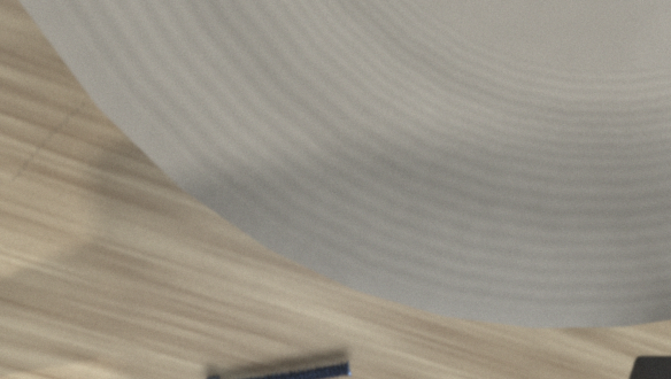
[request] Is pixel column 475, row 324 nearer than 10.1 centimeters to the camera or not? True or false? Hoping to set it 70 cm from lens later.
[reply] False.
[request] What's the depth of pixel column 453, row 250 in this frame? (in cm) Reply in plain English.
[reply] Relative to the camera, pixel column 453, row 250 sits at a depth of 9.9 centimeters.
